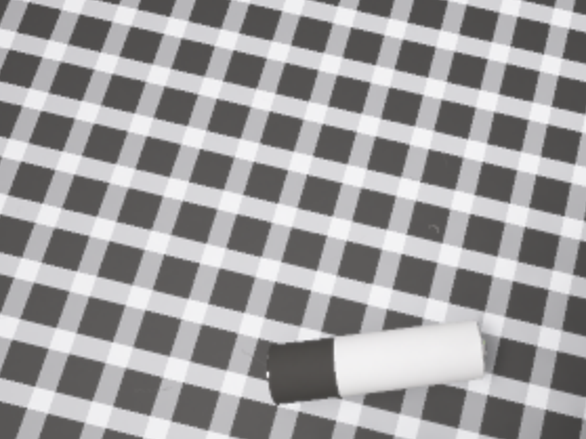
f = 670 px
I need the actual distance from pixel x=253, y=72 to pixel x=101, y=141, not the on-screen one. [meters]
Approximately 0.044 m.
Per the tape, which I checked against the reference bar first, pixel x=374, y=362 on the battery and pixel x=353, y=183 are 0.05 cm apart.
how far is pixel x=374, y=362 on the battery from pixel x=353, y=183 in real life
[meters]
It looks closer to 0.05 m, so I'd double-check that 0.05 cm.
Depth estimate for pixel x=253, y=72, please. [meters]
0.193 m from the camera.
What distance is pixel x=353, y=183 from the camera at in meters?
Looks like 0.179 m.
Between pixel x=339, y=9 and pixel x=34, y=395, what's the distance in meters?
~0.128 m
